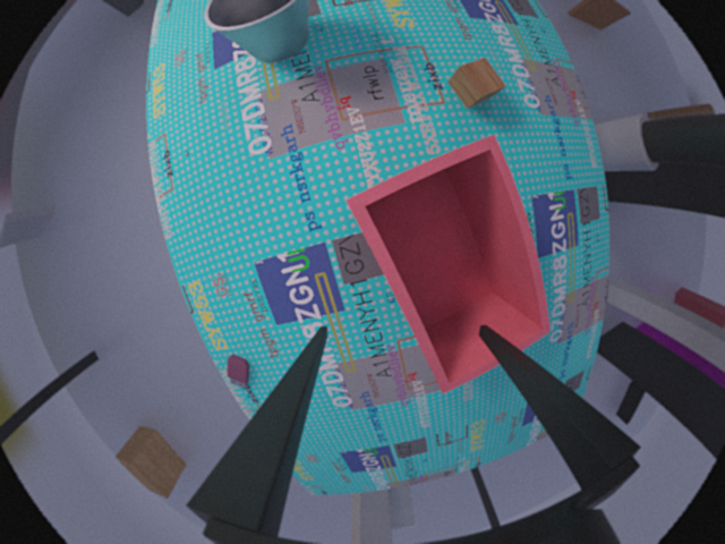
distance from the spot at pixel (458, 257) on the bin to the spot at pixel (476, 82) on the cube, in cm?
15.8 cm
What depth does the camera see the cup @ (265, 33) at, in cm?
11.4 cm
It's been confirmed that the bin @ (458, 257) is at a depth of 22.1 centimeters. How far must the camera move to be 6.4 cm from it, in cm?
15.7 cm
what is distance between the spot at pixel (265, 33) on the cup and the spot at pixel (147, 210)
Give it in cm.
127.1 cm
